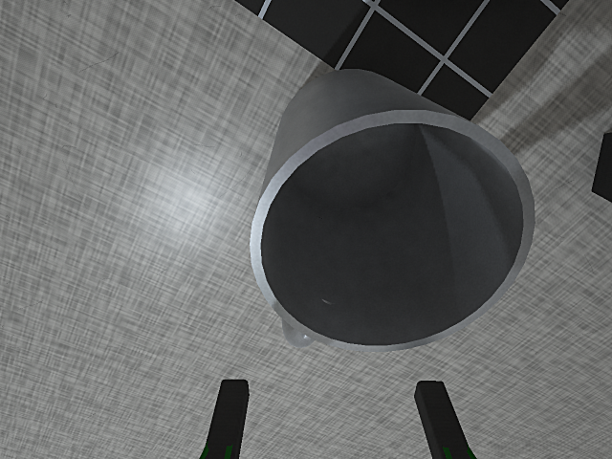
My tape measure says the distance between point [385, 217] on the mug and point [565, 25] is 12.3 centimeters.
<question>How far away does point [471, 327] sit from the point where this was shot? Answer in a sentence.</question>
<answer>It's 26.1 centimeters away.</answer>
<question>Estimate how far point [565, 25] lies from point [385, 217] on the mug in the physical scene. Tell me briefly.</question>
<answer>12.3 centimeters, as you mentioned.</answer>
